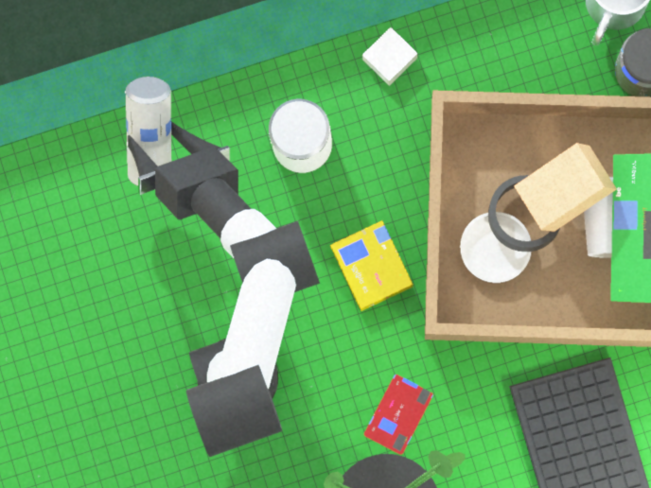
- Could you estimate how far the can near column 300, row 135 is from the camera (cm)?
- 291 cm
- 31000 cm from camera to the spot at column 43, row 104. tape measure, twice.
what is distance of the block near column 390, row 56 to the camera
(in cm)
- 300 cm
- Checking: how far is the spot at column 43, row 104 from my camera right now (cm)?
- I think there's been a mix-up: it looks like 385 cm, not 31000 cm.
